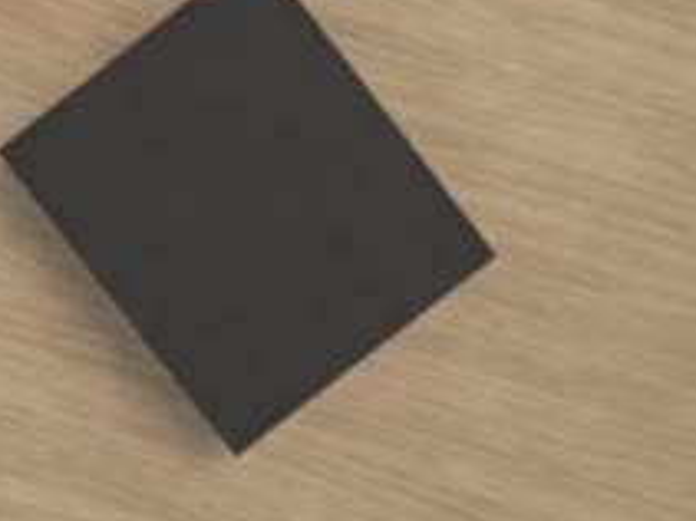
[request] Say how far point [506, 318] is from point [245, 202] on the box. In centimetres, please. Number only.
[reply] 8.1
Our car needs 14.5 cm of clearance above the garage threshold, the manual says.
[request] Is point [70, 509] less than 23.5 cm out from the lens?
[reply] no
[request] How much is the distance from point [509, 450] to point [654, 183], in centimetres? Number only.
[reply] 8.7
